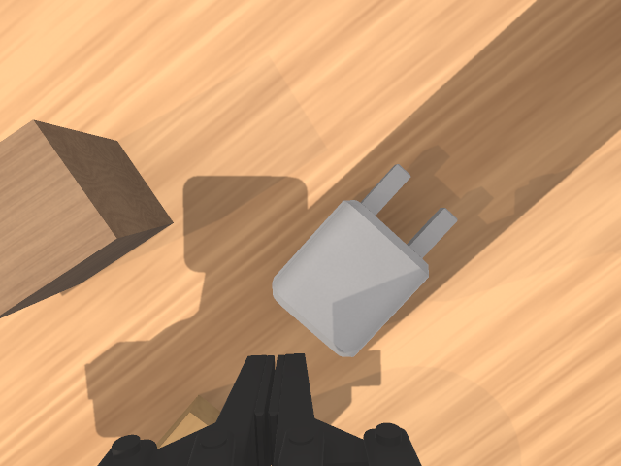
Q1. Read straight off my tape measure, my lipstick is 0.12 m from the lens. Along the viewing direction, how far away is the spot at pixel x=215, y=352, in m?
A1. 0.158

